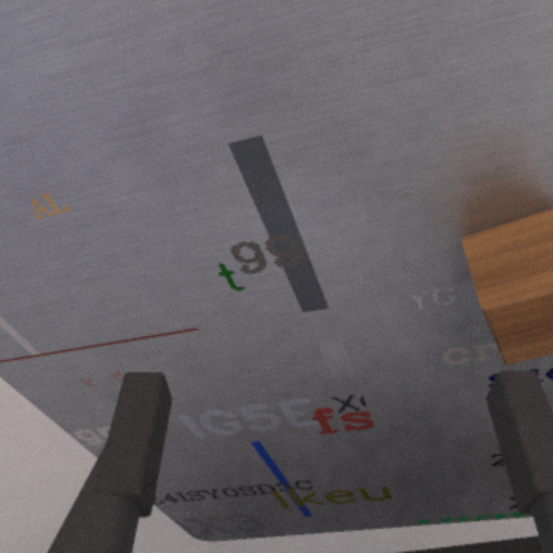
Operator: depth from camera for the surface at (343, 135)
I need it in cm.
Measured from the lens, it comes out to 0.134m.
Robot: 13.4 cm
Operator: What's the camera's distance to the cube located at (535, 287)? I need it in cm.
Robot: 13.3 cm
